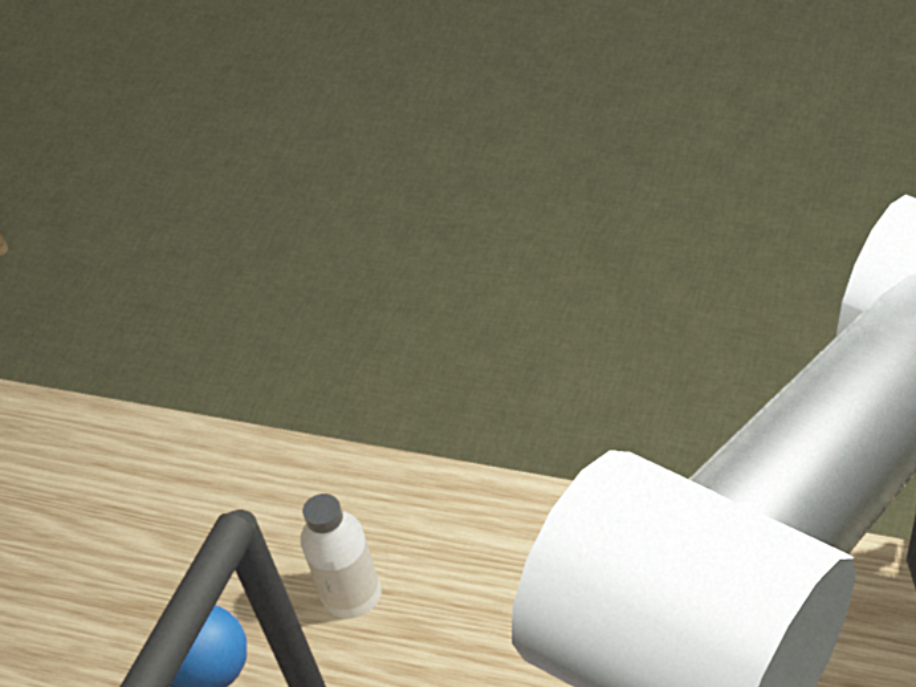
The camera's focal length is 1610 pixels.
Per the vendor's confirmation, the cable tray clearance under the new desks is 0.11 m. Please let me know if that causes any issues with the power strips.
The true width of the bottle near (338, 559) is 0.05 m.
